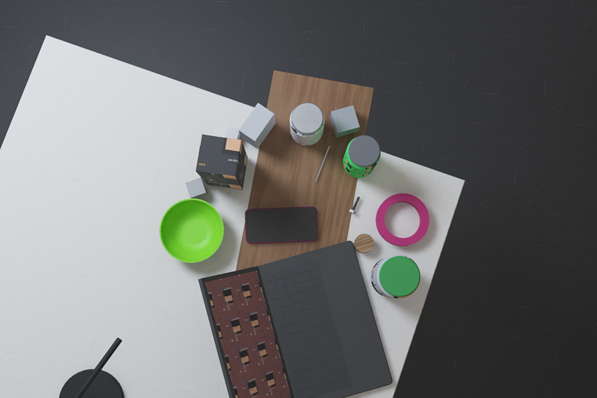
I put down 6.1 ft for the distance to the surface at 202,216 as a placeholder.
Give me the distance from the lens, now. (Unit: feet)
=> approximately 5.3 ft
